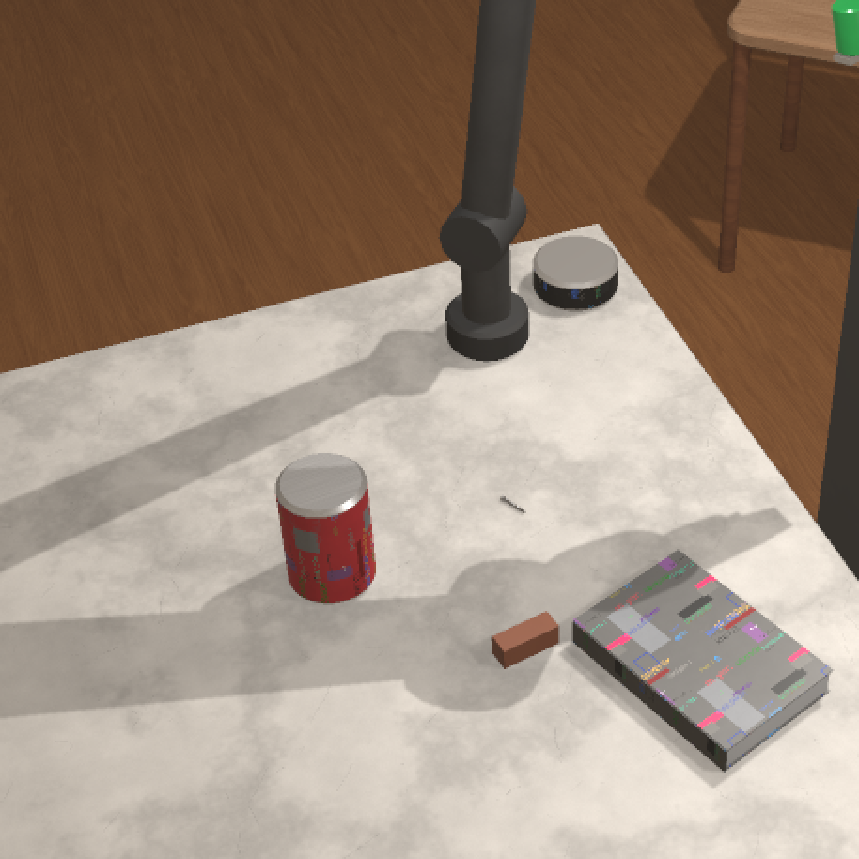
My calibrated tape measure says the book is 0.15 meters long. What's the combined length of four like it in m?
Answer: 0.6 meters
